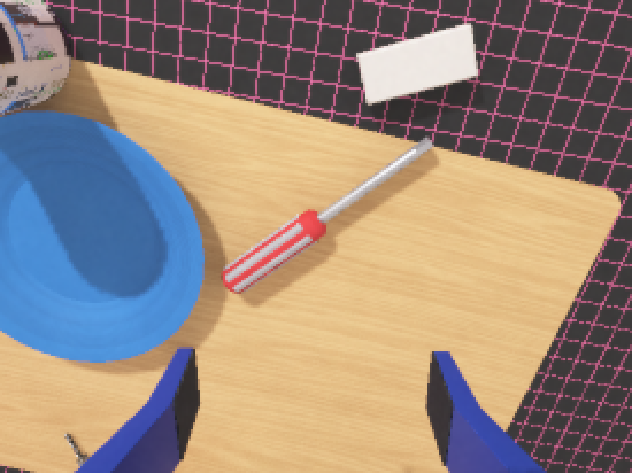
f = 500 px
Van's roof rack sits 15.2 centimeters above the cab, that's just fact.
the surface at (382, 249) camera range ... 33.6 centimeters
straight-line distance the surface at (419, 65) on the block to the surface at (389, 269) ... 13.4 centimeters
